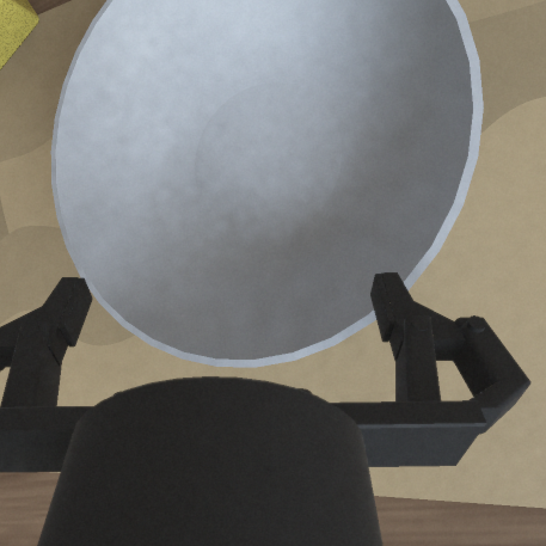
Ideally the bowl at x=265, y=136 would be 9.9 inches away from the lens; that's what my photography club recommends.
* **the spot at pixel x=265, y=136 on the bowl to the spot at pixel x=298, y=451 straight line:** 6.8 inches
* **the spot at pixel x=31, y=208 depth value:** 10.7 inches
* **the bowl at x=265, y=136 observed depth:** 8.4 inches
